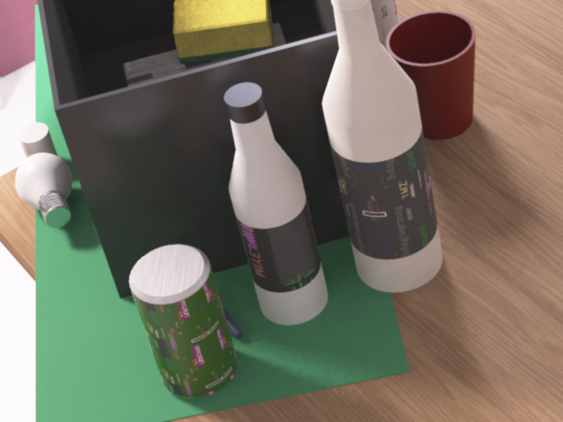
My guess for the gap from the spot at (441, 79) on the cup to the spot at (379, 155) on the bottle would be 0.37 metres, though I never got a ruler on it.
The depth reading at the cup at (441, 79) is 1.52 metres.
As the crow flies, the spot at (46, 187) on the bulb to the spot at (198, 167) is 0.21 metres.
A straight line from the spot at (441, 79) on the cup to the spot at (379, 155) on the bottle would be 0.21 metres long.
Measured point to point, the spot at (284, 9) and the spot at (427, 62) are 0.24 metres apart.
